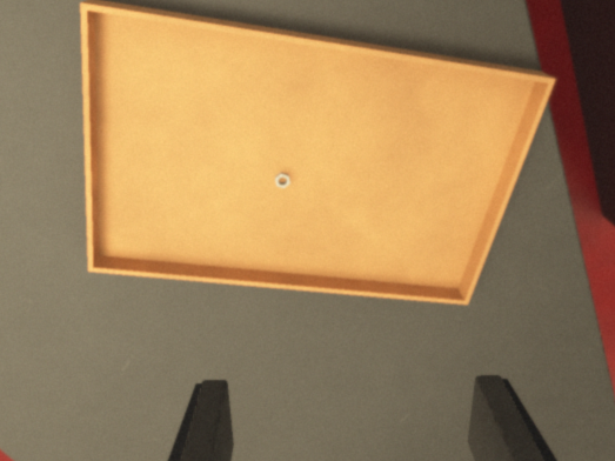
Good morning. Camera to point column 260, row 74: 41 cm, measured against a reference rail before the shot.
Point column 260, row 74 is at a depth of 41 cm.
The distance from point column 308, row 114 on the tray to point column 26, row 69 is 21 cm.
